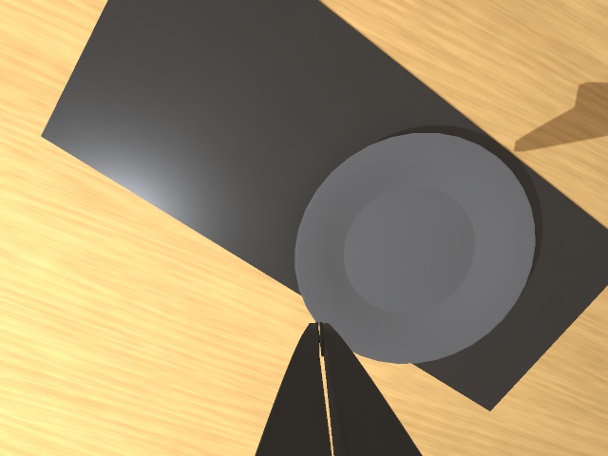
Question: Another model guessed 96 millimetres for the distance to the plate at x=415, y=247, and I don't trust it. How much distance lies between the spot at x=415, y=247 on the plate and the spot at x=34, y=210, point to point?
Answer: 414 millimetres

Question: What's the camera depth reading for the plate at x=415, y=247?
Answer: 376 millimetres

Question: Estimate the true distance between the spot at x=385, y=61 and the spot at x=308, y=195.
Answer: 153 millimetres

